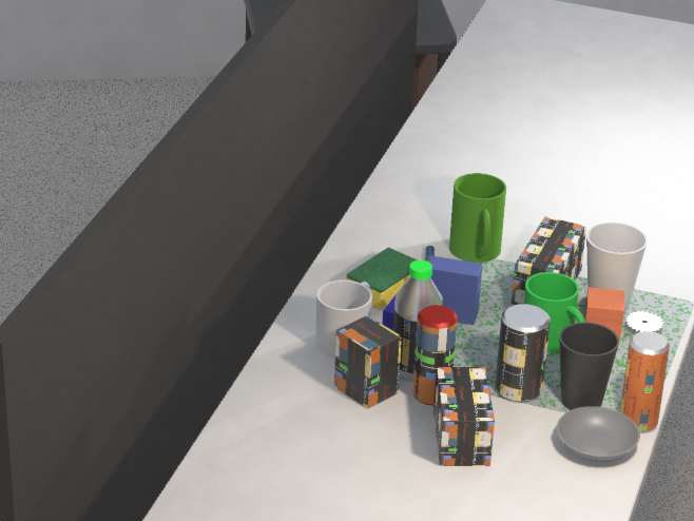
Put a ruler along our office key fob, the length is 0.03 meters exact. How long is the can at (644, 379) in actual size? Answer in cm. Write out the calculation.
Depth ≈ 268.3 cm
Edge pixels: (637, 425), (651, 332)
Size in pixels = √((651 − 637)² + (425 − 332)²) = 94 px
Focal length ≈ 2020 px
True size = depth × size in pixels ÷ focal length = 268.3 × 94 ÷ 2020 = 12.5 cm
